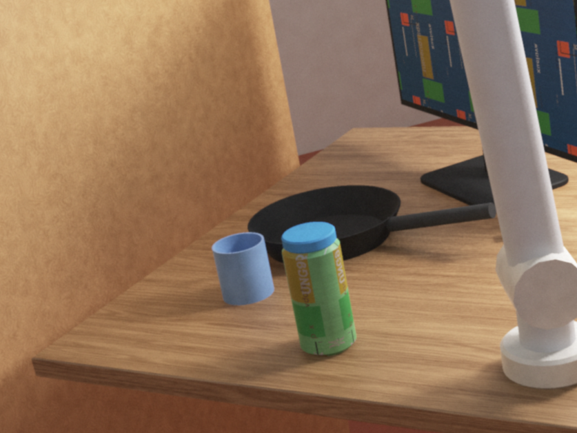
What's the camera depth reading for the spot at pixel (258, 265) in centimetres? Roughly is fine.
Somewhere near 151 cm.
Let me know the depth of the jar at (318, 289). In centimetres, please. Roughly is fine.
130 cm or so.
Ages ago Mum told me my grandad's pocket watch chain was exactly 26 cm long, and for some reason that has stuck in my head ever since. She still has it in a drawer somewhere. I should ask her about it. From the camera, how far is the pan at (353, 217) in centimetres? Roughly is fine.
Close to 175 cm.
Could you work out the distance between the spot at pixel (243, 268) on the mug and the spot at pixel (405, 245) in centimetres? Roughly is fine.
roughly 26 cm
